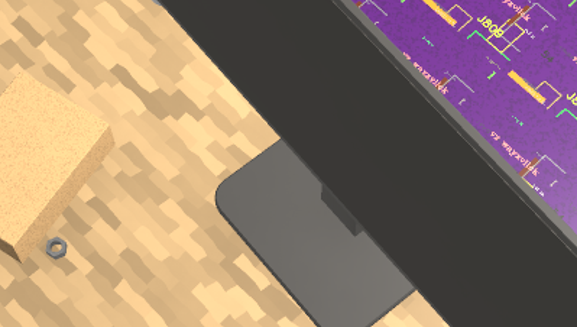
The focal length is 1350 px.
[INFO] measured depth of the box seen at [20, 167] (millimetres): 1391
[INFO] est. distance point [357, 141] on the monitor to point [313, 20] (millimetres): 137
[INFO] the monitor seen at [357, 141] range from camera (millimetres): 1170
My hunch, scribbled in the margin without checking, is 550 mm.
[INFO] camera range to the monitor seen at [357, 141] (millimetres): 1170
